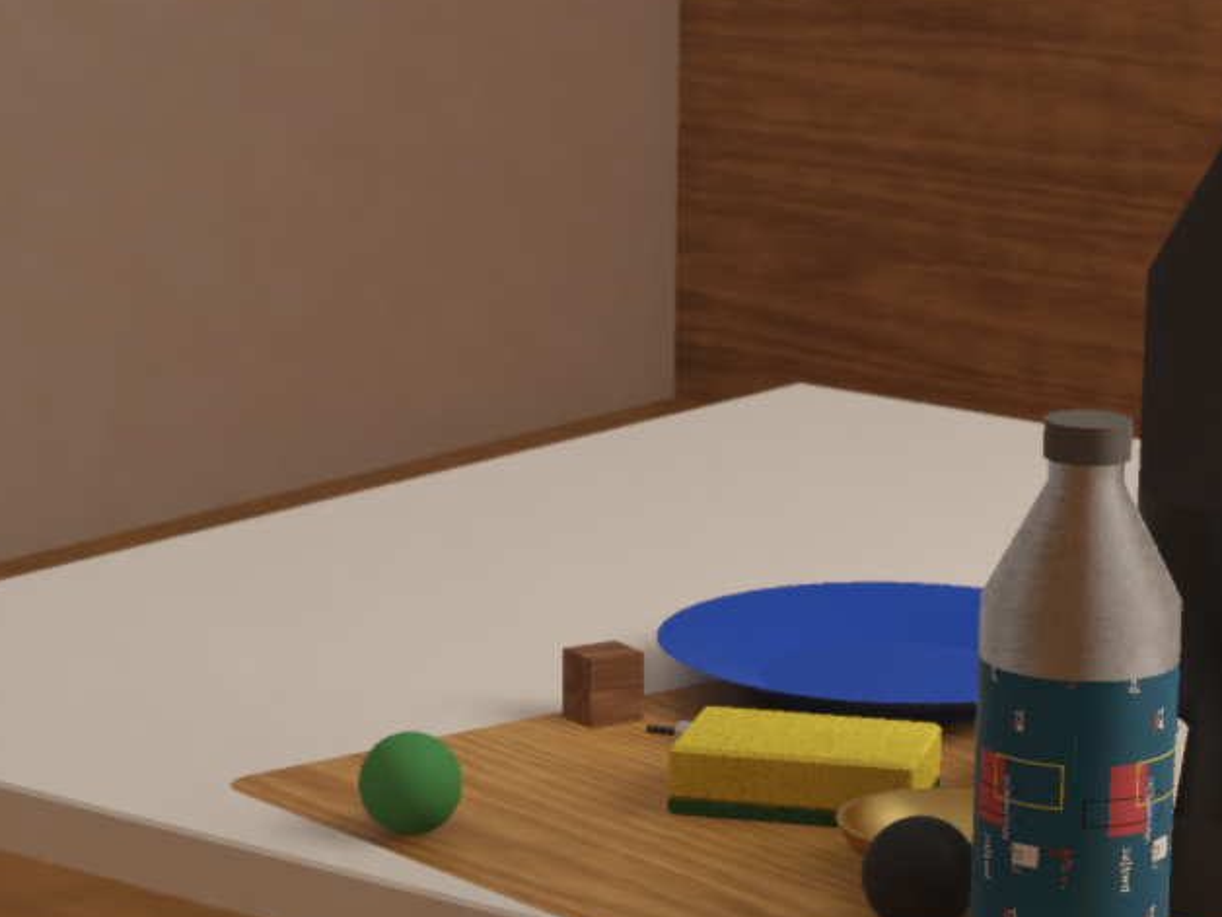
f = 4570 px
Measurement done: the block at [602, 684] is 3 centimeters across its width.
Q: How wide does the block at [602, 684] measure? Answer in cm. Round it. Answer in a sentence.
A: The stated value is 3 centimeters.
